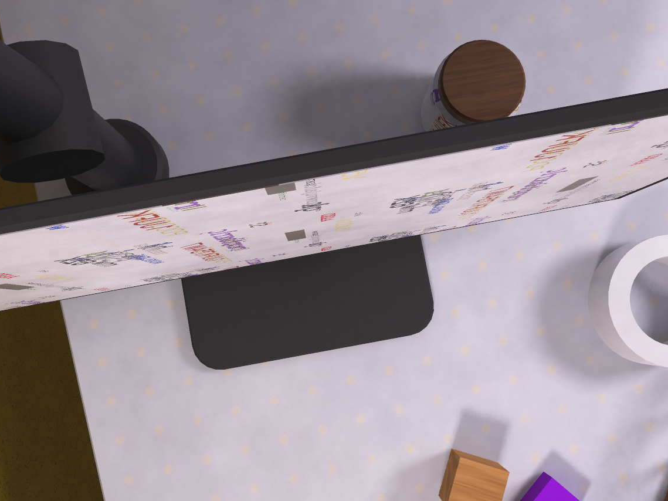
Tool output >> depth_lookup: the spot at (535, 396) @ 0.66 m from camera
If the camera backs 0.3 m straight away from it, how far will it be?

It works out to 0.96 m.

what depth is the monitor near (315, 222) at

The camera is separated from the monitor near (315, 222) by 0.399 m.

